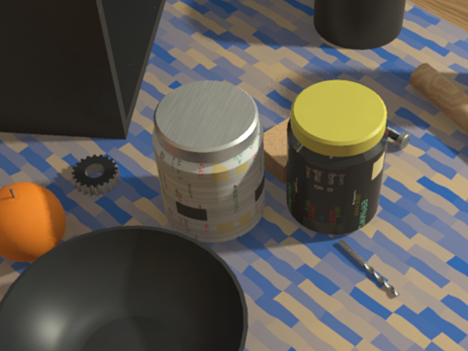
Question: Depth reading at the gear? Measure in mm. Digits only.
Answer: 659

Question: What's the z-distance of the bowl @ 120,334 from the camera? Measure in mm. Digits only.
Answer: 577

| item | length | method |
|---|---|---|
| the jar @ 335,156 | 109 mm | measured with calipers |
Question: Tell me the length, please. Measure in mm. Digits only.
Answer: 109

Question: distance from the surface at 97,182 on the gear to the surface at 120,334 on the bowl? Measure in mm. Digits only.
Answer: 136

